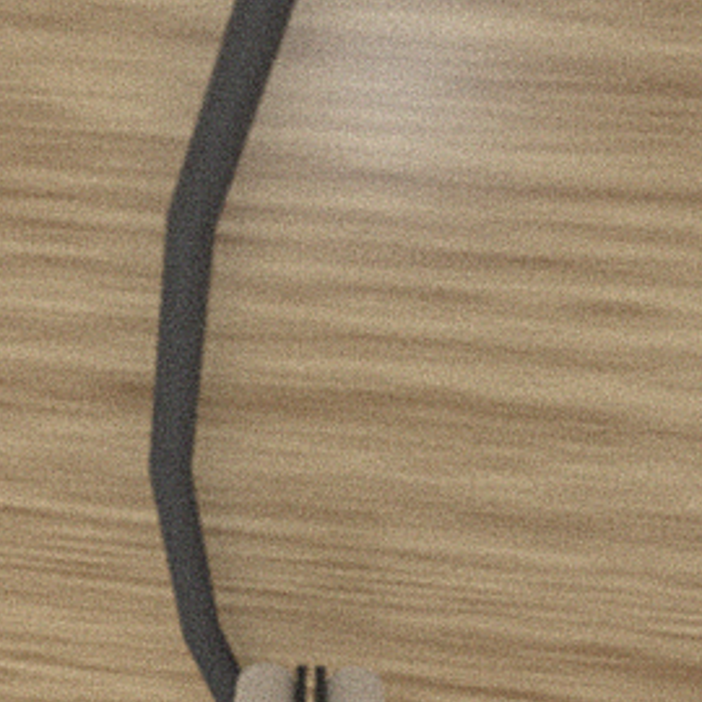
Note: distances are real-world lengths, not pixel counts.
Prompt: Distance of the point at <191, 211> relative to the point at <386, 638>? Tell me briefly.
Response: Around 6.6 centimeters, point to point.

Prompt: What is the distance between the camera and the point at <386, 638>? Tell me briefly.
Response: 11.5 centimeters from the camera.

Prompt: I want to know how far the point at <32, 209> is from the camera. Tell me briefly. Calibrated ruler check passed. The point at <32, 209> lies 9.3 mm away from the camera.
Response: 9.3 mm can't be right. It looks like about 9.3 centimeters.

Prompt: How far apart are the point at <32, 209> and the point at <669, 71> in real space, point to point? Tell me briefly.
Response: It's about 6.9 centimeters.

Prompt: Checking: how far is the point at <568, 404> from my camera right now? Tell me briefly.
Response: 9.9 centimeters, roughly.

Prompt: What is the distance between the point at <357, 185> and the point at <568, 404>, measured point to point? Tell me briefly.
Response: The distance is about 3.6 centimeters.

